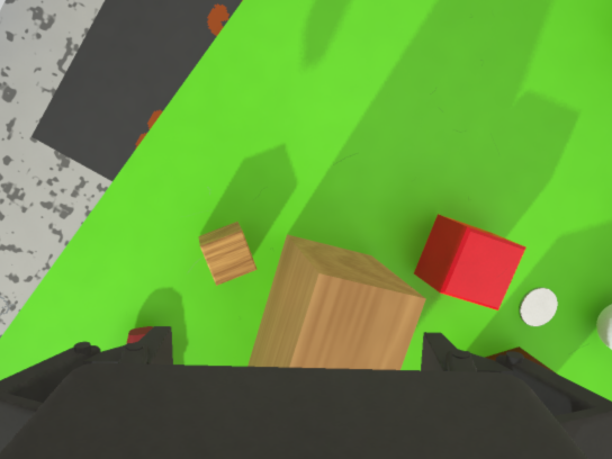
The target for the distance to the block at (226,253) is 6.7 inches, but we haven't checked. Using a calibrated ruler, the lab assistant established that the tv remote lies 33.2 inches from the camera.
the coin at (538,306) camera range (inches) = 10.4
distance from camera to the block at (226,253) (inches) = 8.2
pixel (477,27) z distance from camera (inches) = 9
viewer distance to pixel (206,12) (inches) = 8.1
